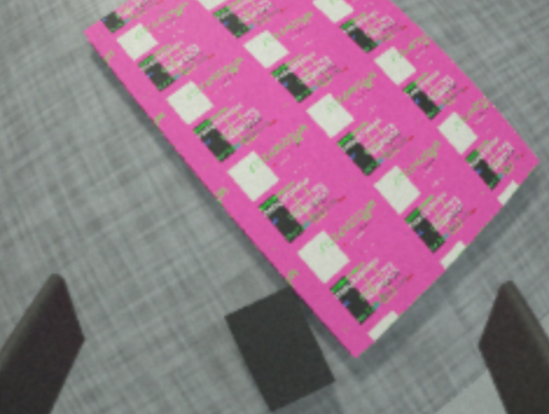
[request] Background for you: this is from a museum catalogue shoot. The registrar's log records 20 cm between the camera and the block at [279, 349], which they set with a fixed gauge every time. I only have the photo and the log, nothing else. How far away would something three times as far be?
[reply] 60 cm
